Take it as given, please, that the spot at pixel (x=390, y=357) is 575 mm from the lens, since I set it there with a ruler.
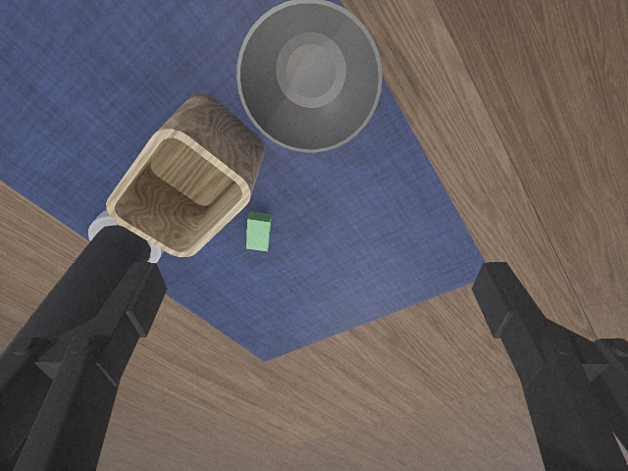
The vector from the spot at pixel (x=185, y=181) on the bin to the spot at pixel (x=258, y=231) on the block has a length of 94 mm.
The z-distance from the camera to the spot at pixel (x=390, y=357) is 575 mm.
